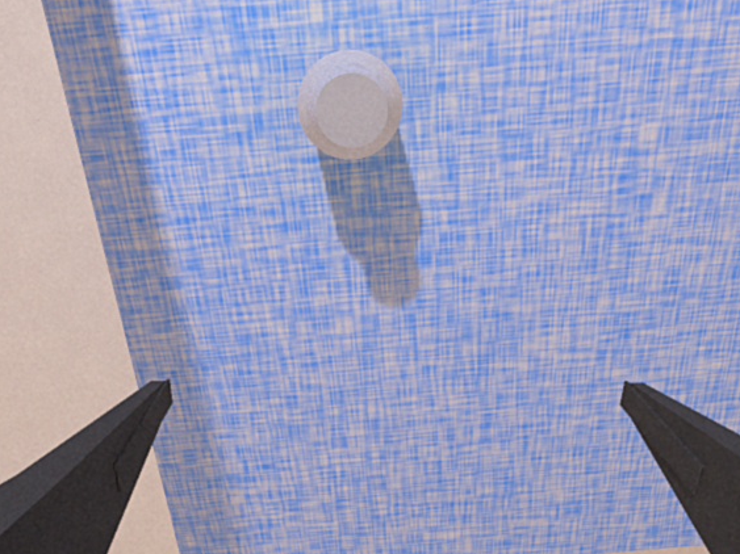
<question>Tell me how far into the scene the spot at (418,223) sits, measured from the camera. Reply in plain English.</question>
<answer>Relative to the camera, the spot at (418,223) sits at a depth of 354 millimeters.</answer>
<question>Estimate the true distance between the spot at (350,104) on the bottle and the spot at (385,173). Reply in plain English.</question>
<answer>A string stretched from the spot at (350,104) on the bottle to the spot at (385,173) would measure 122 millimeters.</answer>
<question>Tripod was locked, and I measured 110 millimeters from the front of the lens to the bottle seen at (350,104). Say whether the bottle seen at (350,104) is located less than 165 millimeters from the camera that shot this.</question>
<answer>Yes.</answer>
